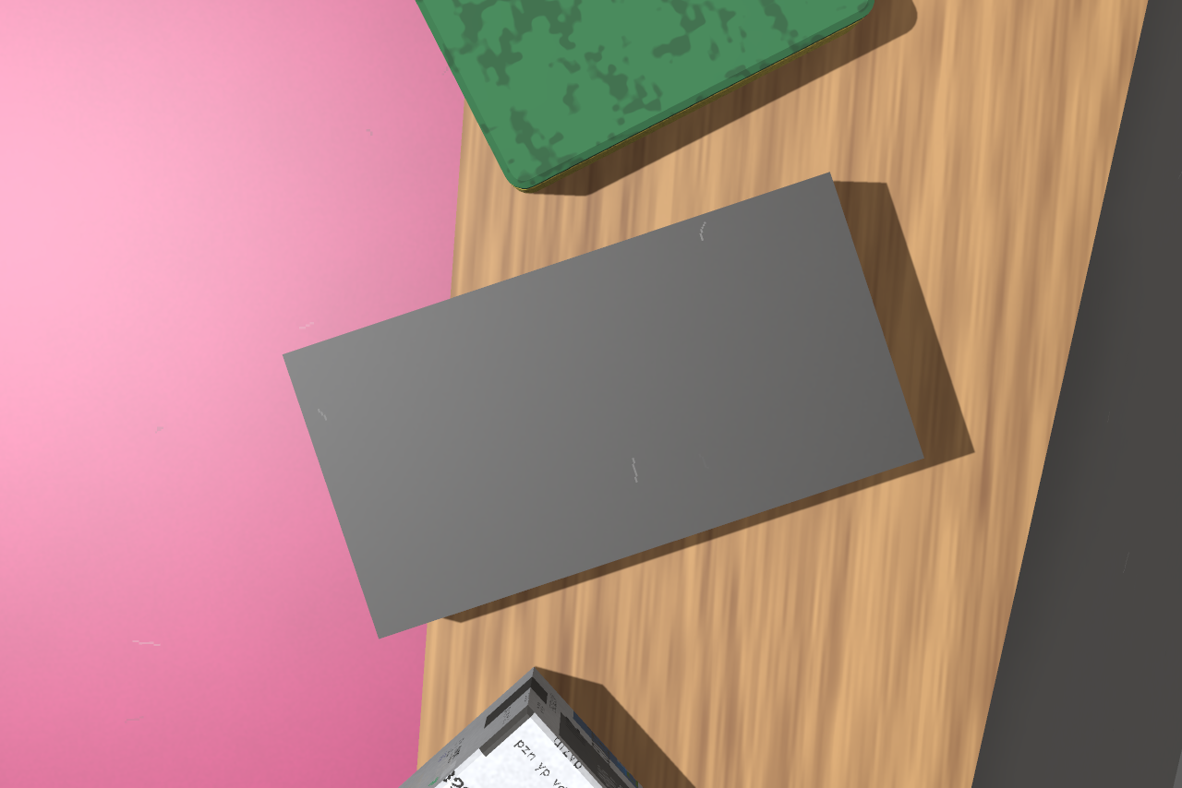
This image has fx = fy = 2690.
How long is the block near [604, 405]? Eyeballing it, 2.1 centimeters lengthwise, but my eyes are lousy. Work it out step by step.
Distance ≈ 37.4 cm
Opposite edges: (330, 496), (876, 315)
Size in pixels = √((876 - 330)² + (496 - 315)²) = 575 px
Actual size = distance × size in pixels / focal length = 37.4 × 575 / 2690 = 8.0 cm
